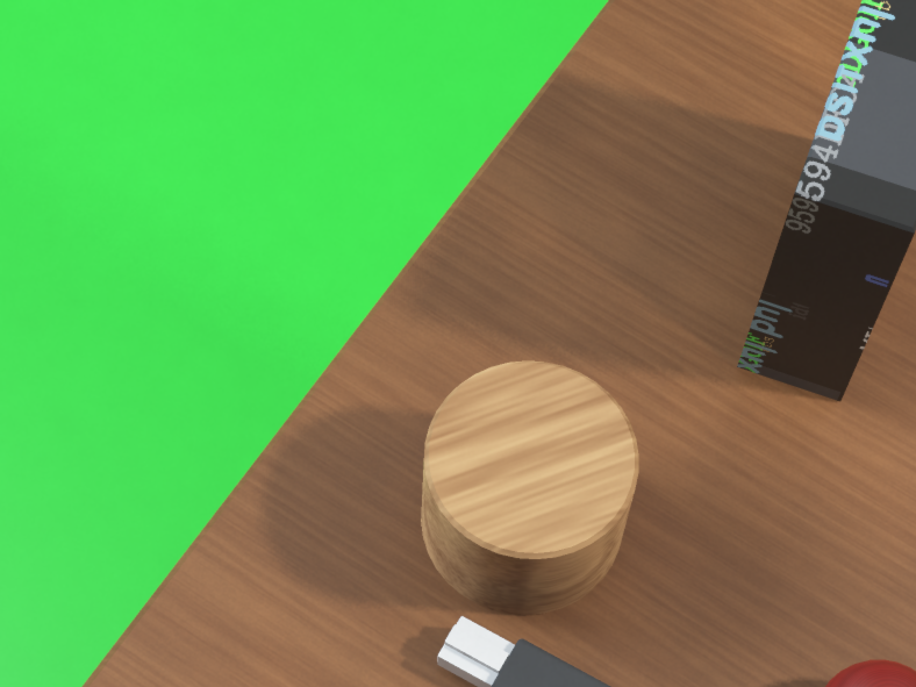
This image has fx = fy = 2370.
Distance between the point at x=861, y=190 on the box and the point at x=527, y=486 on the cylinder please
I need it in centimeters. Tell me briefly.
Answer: Just about 10.1 centimetres.
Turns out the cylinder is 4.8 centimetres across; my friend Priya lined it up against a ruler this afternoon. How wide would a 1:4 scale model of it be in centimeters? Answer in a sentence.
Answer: That comes to 1.2 centimetres.
